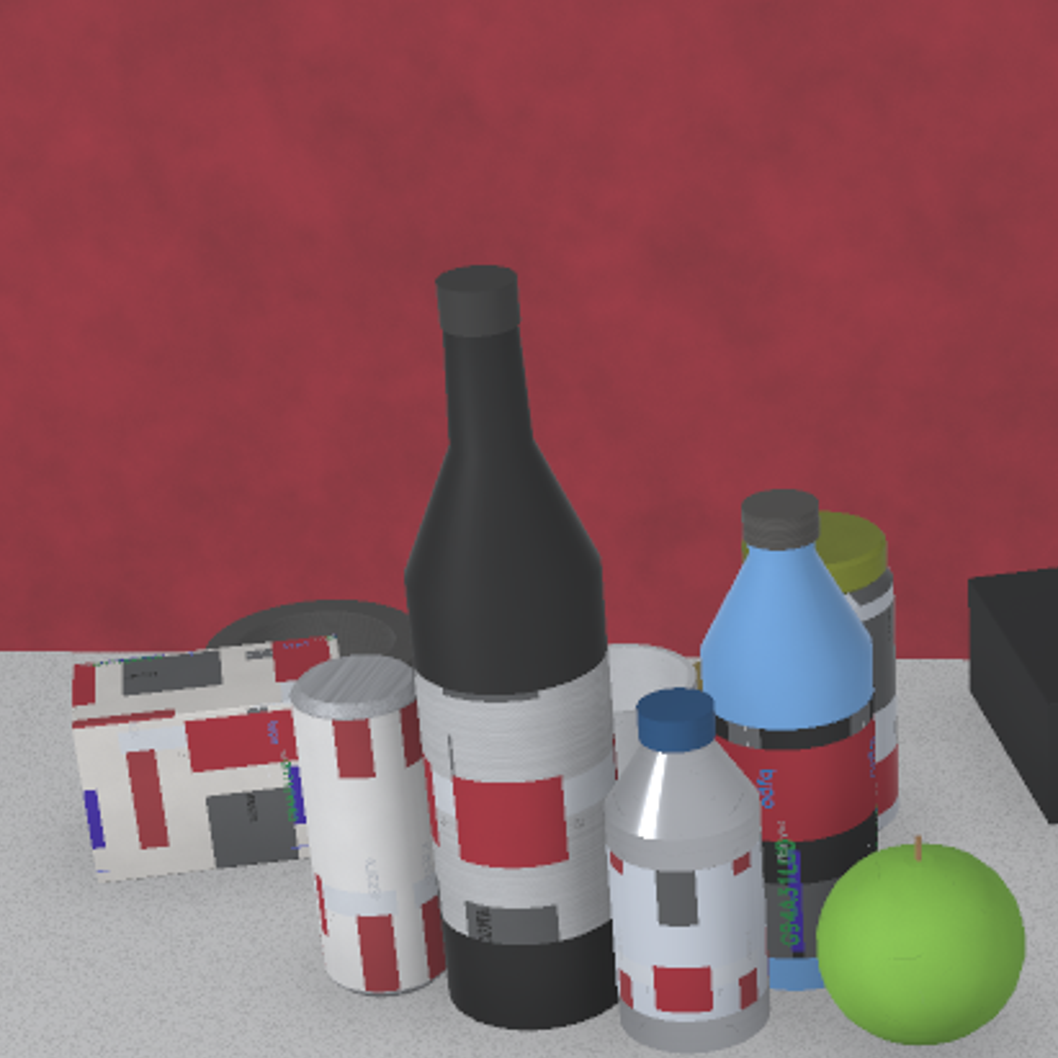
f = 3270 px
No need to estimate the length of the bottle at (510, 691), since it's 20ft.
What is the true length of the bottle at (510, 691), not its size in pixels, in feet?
It looks closer to 1ft, so I'd double-check that 20ft.
